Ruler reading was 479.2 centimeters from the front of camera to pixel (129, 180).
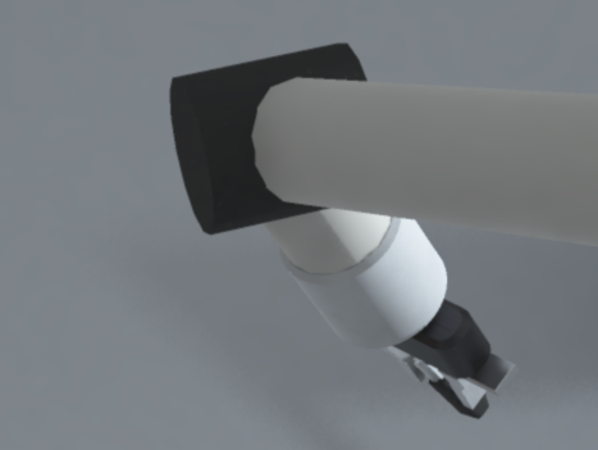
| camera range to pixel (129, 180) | 479.2 centimeters |
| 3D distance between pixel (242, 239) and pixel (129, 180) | 33.5 centimeters |
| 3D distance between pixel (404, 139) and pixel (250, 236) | 338.6 centimeters |
